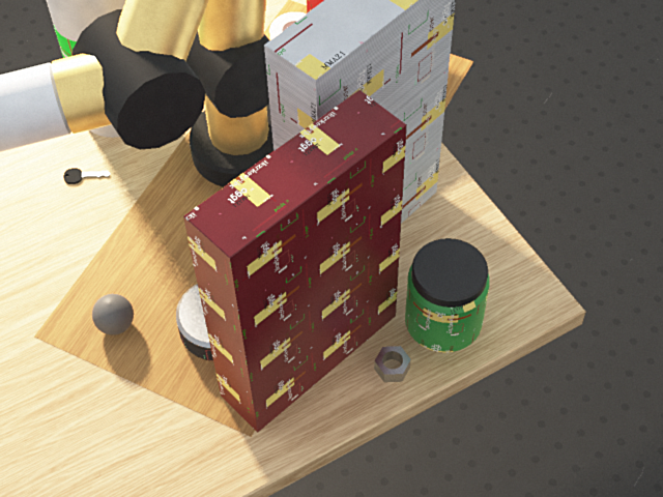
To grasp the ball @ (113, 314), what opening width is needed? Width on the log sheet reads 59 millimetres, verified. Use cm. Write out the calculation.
Actual span = 5.9 cm (as stated)
No estimate is needed, so the answer is 5.9 cm.
